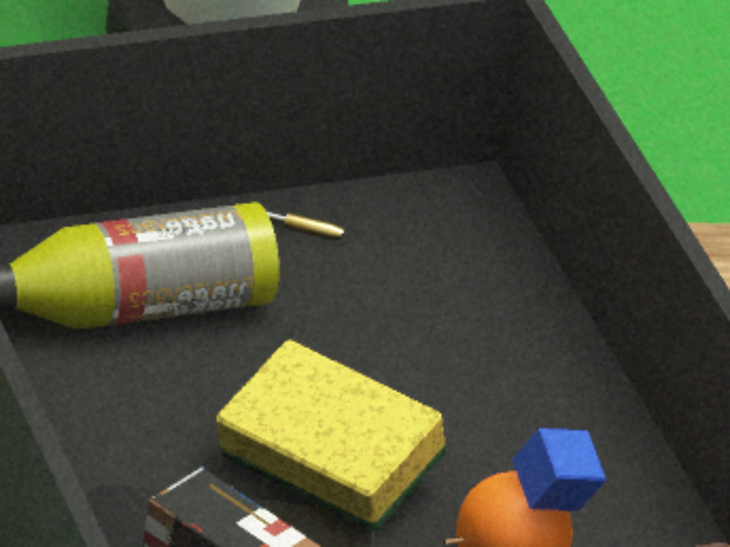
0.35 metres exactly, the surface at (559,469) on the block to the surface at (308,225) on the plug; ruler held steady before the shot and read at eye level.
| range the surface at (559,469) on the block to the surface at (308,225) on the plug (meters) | 0.35 |
